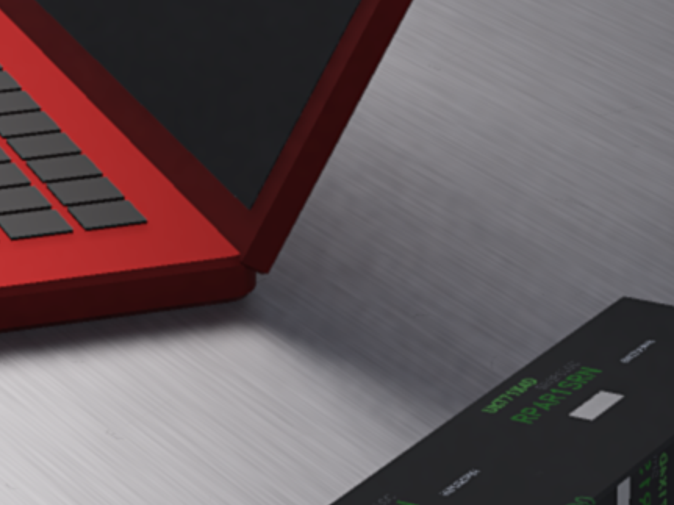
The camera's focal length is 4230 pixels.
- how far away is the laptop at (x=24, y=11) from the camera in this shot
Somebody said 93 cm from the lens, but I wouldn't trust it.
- 120.5 cm.
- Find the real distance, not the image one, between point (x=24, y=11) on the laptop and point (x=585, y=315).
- 25.1 cm.
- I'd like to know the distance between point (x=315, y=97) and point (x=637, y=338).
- 15.1 cm.
